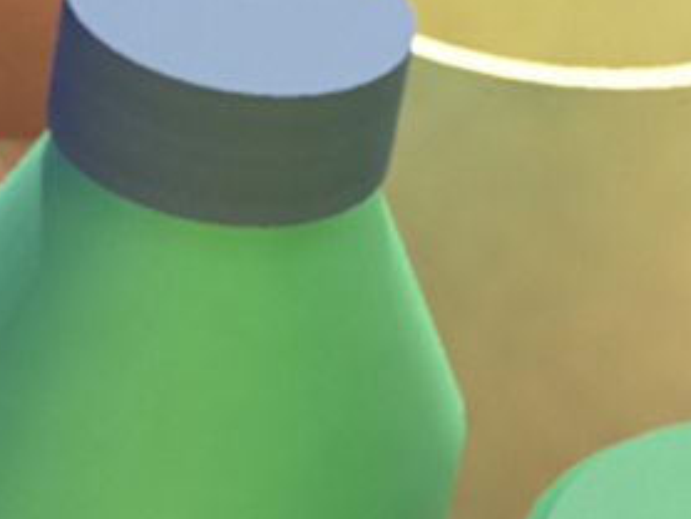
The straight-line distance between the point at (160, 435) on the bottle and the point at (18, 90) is 22.4 cm.
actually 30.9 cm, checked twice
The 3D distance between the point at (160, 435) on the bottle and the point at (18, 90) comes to 30.9 cm.
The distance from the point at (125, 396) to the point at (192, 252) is 1.9 cm.
